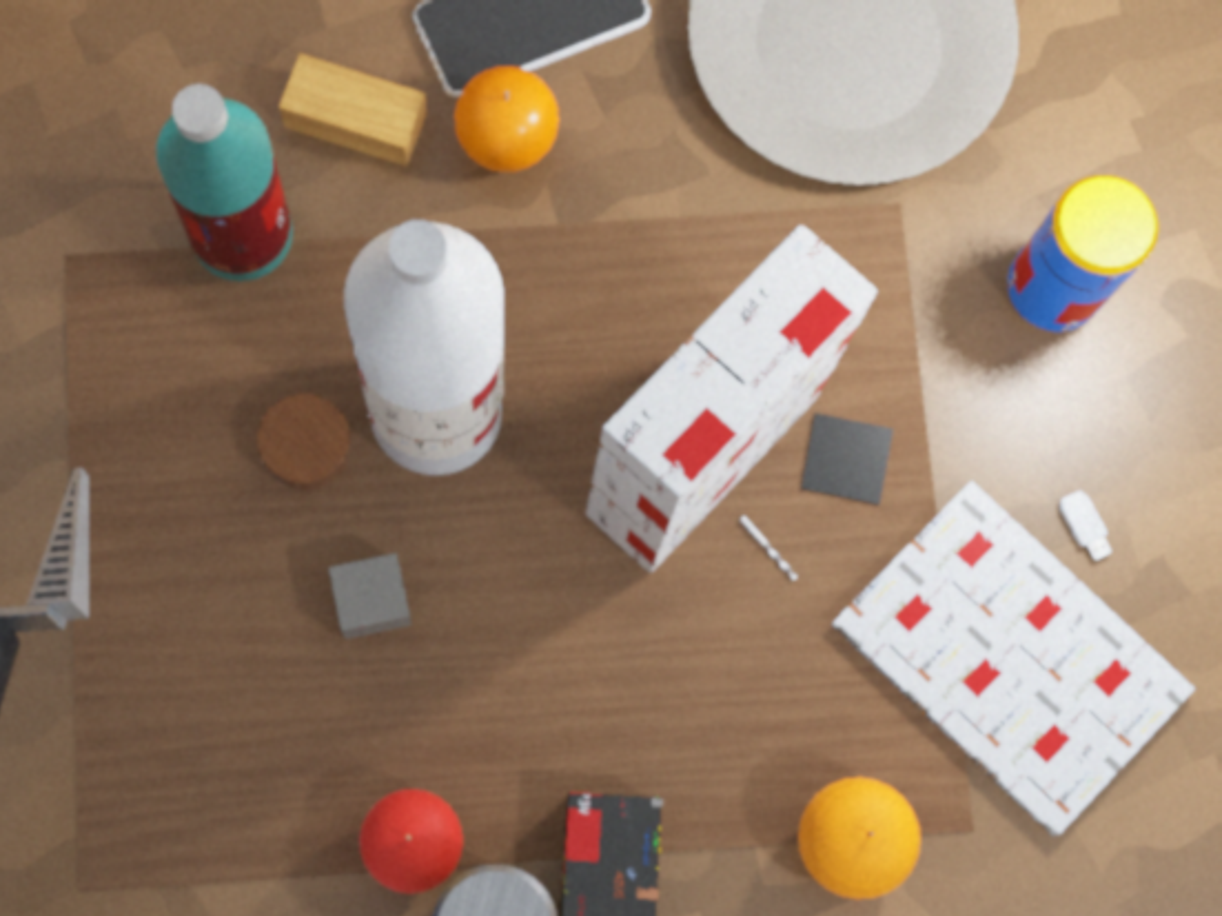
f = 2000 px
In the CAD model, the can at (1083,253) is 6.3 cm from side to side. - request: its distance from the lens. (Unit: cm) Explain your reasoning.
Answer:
Real span ≈ 6.3 cm (given)
Endpoints: (1045, 219), (1118, 287)
Span in the image = √((1118 − 1045)² + (287 − 219)²) = 100 px
Distance from the camera = focal length × real span ÷ span in the image = 2000 × 6.3 ÷ 100 = 126.0 cm
